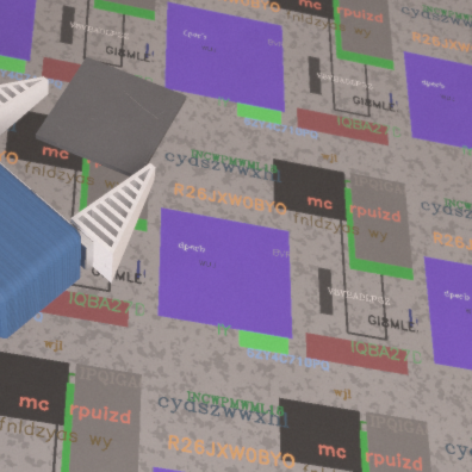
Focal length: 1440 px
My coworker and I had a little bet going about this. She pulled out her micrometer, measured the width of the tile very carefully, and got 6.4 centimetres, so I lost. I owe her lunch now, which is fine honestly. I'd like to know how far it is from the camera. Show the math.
True span = 6.4 cm (as stated)
Edge pixels: (61, 96), (162, 137)
Span in pixels = sqrt((162 - 61)^2 + (137 - 96)^2) = 109 px
Distance = focal length * true span / span in pixels = 1440 * 6.4 / 109 = 84.6 cm
